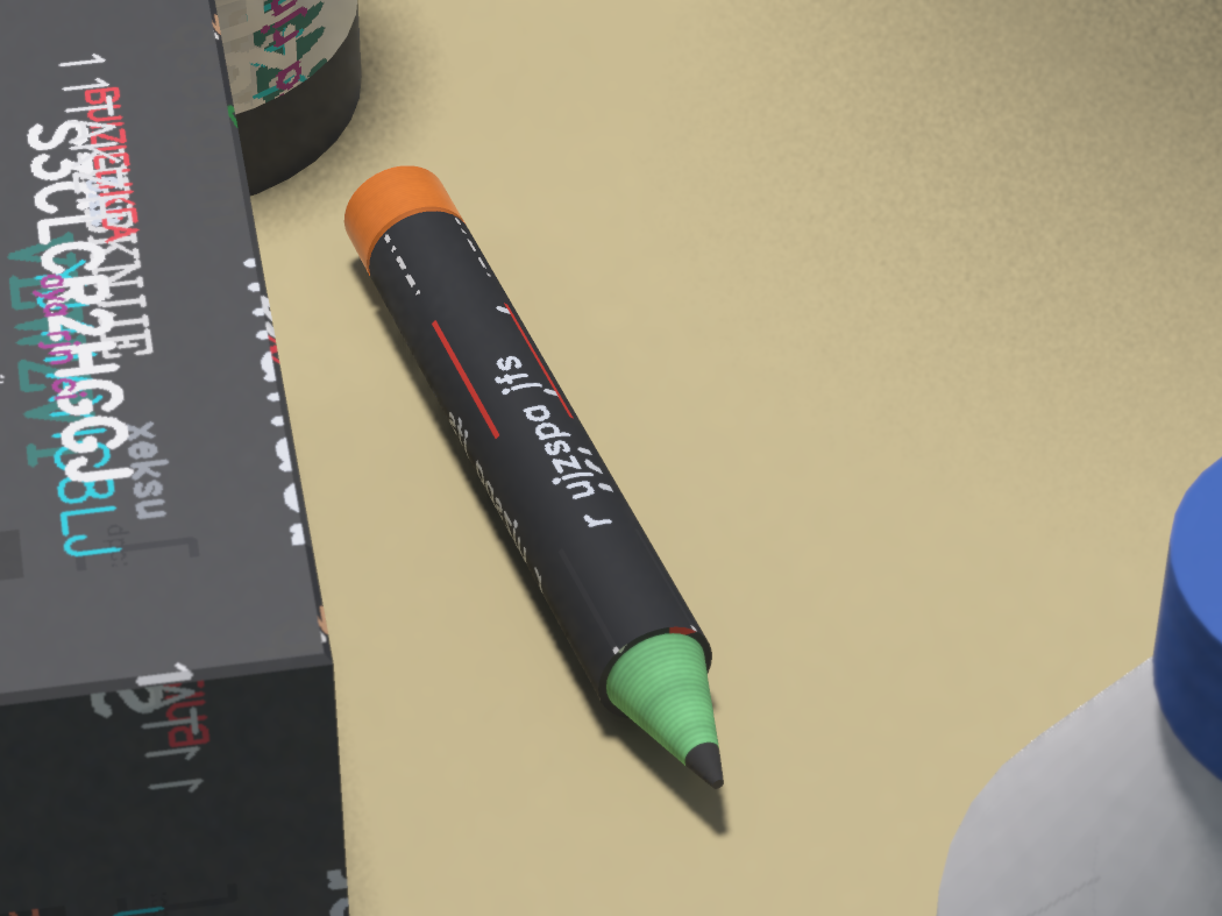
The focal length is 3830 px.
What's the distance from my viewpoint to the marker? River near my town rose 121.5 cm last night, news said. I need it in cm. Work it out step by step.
Physical size: about 1.4 cm
Opposite edges: (497, 508), (597, 453)
Size in pixels = sqrt((597 - 497)^2 + (508 - 453)^2) = 114 px
Distance from the camera = focal length * physical size / size in pixels = 3830 * 1.4 / 114 = 47.0 cm
